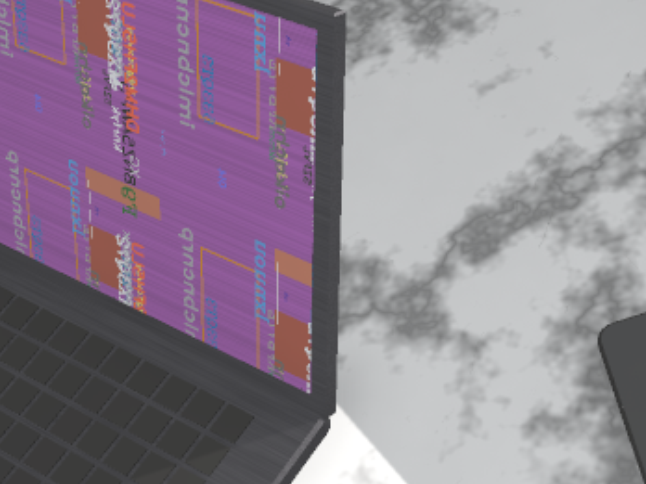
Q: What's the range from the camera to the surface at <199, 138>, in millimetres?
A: about 714 mm
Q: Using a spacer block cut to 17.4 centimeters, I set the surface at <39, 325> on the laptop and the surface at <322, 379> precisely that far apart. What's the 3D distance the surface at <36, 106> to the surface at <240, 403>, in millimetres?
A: about 181 mm
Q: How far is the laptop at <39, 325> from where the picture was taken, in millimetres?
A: about 805 mm
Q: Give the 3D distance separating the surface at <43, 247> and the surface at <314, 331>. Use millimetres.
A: about 185 mm
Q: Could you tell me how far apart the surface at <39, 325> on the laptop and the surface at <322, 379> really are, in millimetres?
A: 174 mm
